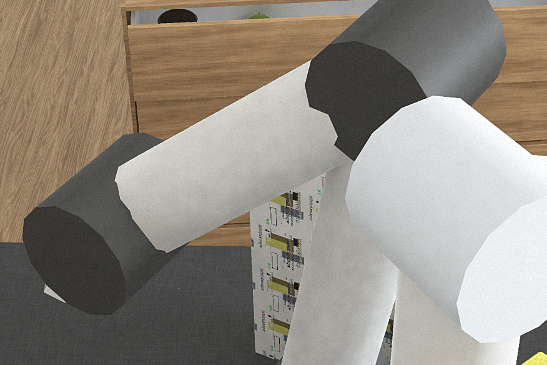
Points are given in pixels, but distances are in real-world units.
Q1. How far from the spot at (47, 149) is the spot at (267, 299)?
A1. 78.6 in

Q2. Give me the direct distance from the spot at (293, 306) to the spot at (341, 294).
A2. 12.1 in

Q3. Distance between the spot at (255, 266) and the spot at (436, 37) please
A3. 20.5 in

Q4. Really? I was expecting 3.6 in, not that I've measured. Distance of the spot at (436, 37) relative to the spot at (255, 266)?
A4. 20.5 in

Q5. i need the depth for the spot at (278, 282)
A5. 59.2 in

